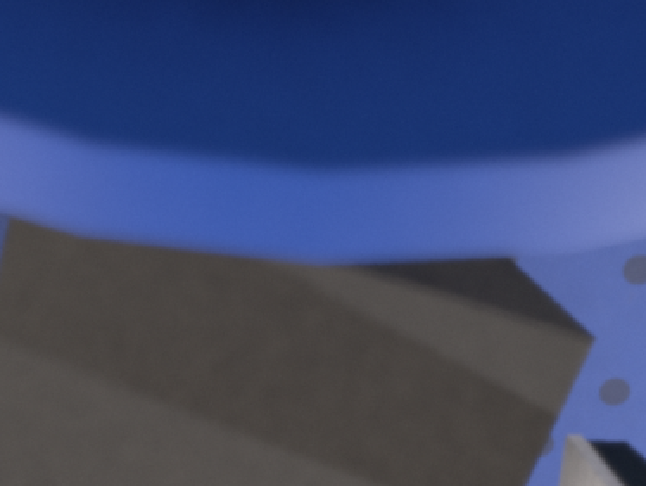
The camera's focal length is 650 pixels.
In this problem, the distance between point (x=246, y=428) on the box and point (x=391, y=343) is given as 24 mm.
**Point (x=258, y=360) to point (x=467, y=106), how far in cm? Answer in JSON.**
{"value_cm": 6.7}

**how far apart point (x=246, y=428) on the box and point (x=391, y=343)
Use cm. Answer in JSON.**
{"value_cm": 2.4}

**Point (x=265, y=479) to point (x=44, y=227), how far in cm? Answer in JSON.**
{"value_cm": 4.8}

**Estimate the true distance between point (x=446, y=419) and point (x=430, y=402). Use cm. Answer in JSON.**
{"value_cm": 0.3}

